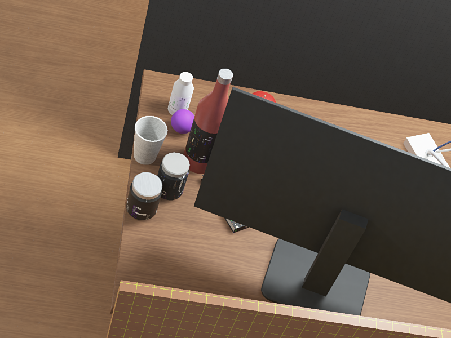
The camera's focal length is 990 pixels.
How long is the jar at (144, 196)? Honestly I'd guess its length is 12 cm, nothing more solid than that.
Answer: Roughly 11 cm at its longest.
